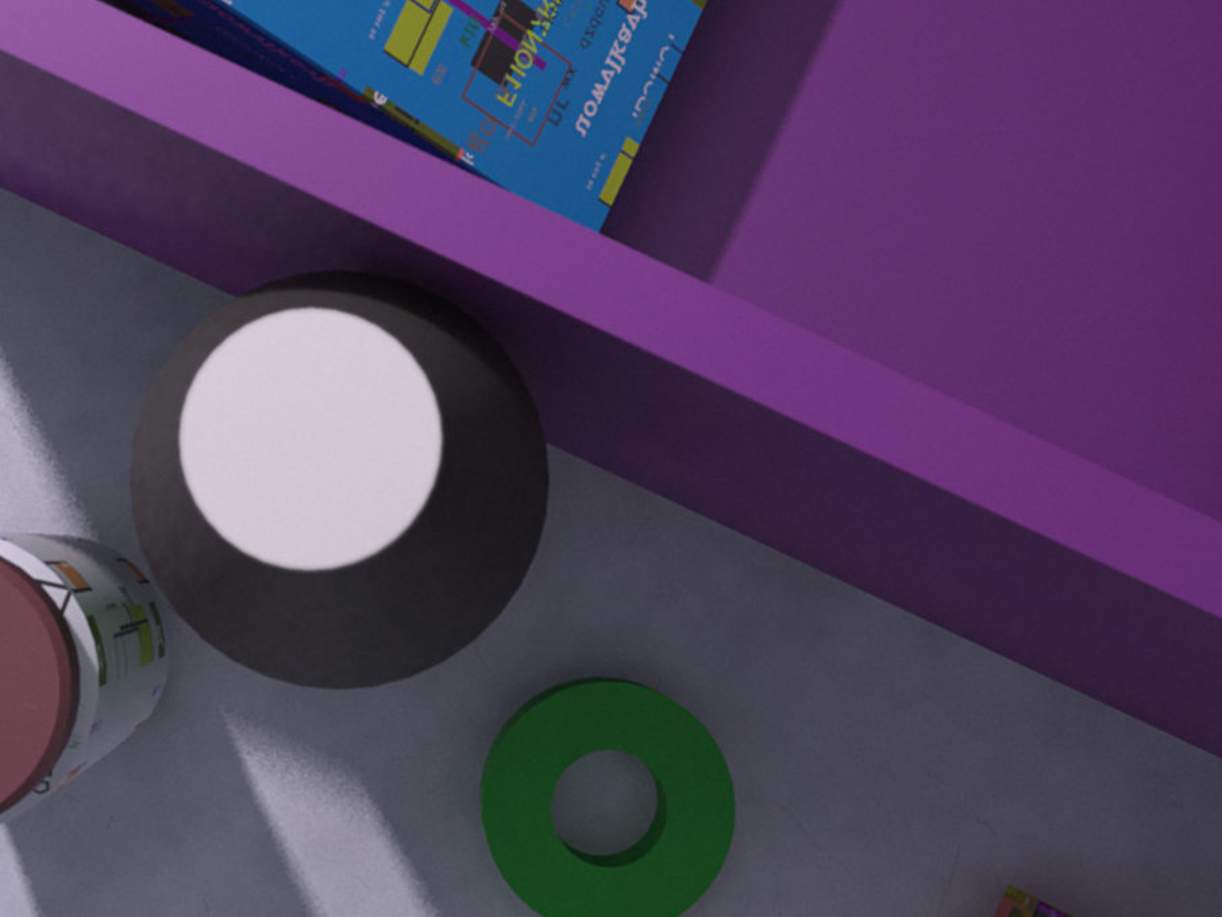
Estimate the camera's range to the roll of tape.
477 mm
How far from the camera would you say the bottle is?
200 mm
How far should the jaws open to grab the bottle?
74 mm
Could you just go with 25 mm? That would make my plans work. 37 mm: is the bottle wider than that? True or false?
true
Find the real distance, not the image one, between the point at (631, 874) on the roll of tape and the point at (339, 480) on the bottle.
307 mm
